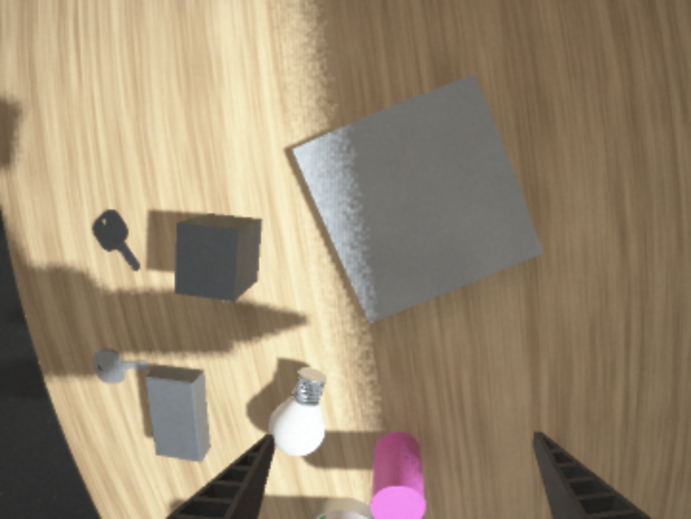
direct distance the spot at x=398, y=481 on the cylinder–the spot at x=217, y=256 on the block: 5.8 in
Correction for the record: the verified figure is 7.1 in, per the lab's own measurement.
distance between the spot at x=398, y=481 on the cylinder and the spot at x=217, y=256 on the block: 7.1 in
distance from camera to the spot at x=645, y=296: 13 in
